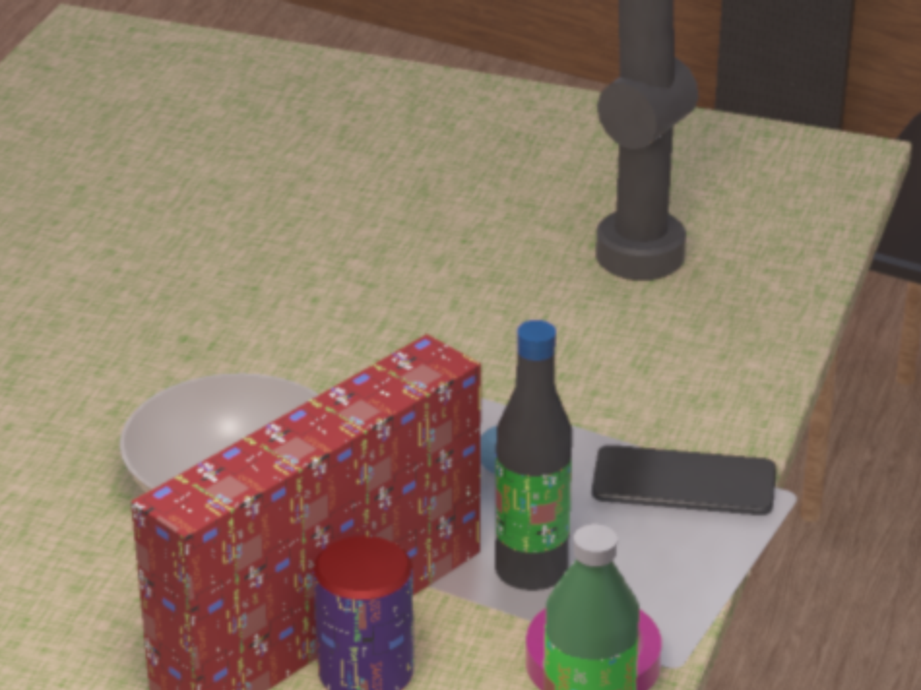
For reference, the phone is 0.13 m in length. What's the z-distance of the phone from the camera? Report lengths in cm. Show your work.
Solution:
Physical span ~ 13.0 cm, as given
Endpoints: (595, 472), (774, 487)
Apparent span = sqrt((774 - 595)**2 + (487 - 472)**2) = 180 px
Focal length ~ 2540 px
Depth = focal length * physical span / apparent span = 2540 * 13.0 / 180 = 183.4 cm
